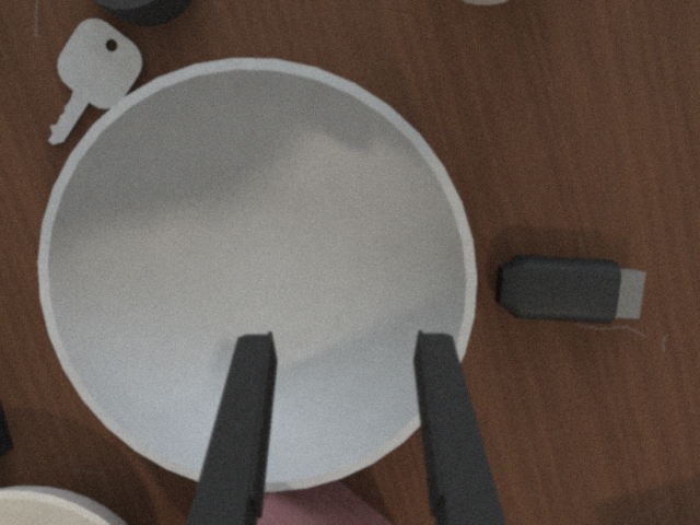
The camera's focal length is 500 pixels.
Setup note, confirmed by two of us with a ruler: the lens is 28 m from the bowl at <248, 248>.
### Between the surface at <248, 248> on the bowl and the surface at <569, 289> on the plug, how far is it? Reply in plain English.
They're about 0.108 m apart.

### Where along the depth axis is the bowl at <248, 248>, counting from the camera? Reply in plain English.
Roughly 0.174 m. The 28 m figure must have the wrong number or unit.

